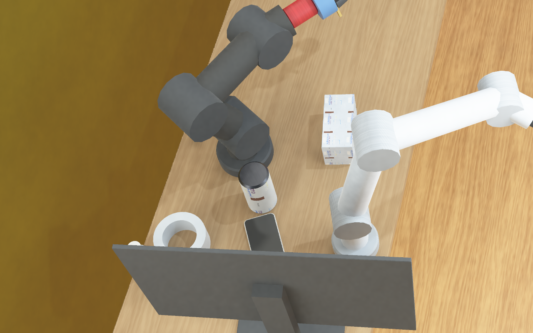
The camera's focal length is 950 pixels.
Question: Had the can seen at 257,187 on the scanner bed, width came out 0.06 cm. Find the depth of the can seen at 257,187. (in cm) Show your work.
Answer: 0.06 cm can't be right, so I'll go by the picture.
True size ≈ 6.3 cm
Edge pixels: (243, 192), (272, 182)
Size in pixels = √((272 - 243)² + (192 - 182)²) = 31 px
Depth = focal length · true size / size in pixels = 950 · 6.3 / 31 = 193.1 cm
